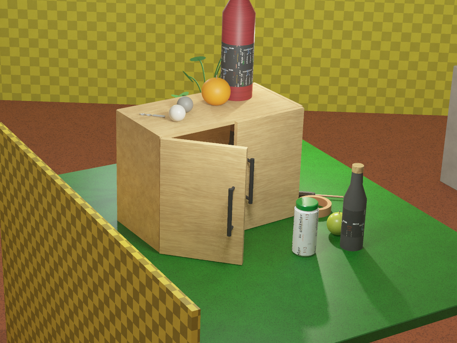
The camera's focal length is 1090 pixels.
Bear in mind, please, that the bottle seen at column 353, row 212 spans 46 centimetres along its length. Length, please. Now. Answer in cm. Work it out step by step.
Real size ~ 46.0 cm (as stated)
There's nothing to calculate: the length is 46.0 cm.
